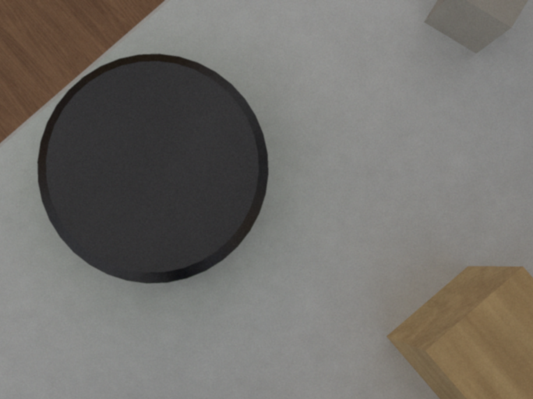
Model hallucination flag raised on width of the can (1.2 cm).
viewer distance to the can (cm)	25.2
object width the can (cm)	8.4
